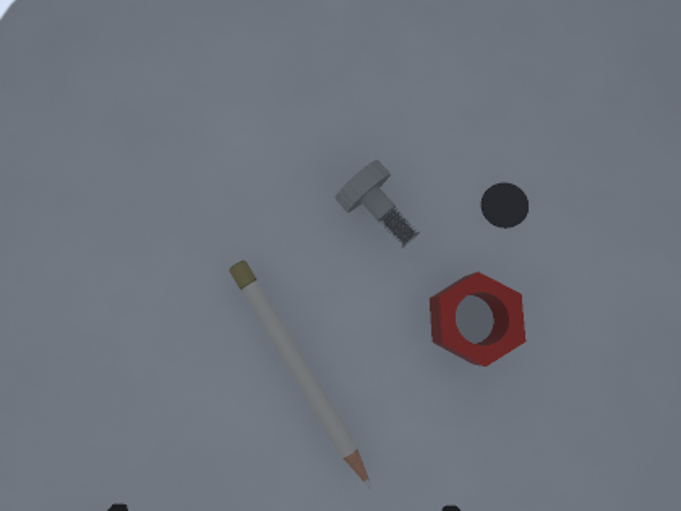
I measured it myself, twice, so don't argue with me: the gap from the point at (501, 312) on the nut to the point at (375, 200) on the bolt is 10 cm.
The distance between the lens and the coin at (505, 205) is 35.1 cm.
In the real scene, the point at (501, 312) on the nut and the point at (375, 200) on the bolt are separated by 10 cm, point to point.
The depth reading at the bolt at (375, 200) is 32.2 cm.
